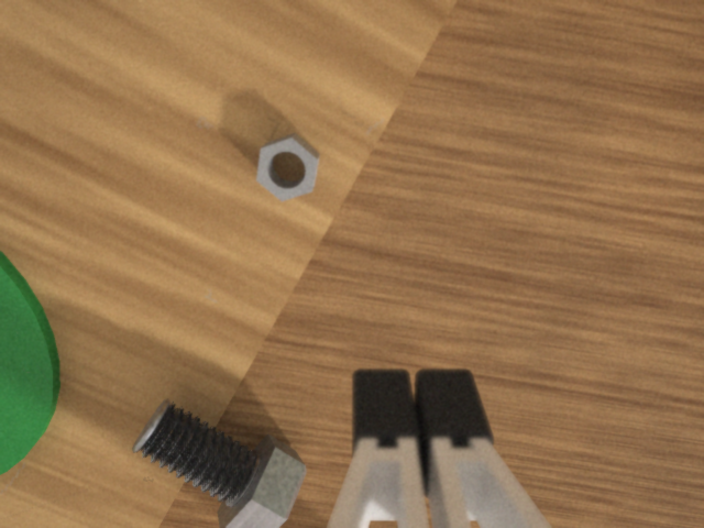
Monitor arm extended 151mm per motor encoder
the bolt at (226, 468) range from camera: 149mm
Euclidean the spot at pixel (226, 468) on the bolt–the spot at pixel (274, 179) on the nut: 75mm
